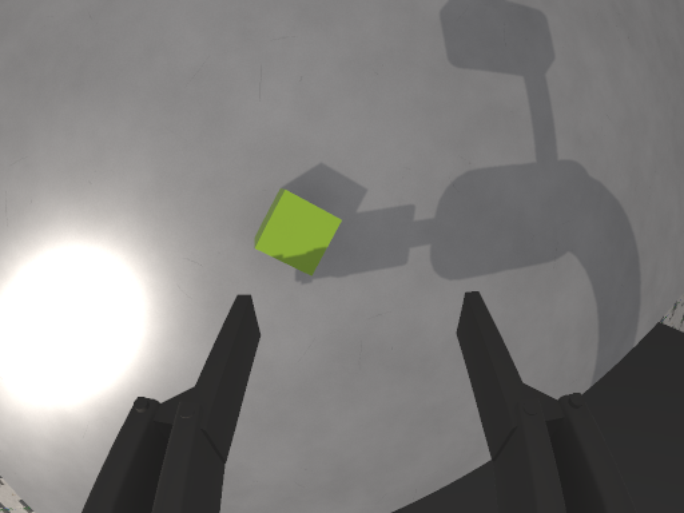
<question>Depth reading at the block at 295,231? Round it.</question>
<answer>14 cm</answer>
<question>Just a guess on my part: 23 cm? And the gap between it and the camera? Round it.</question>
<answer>14 cm</answer>
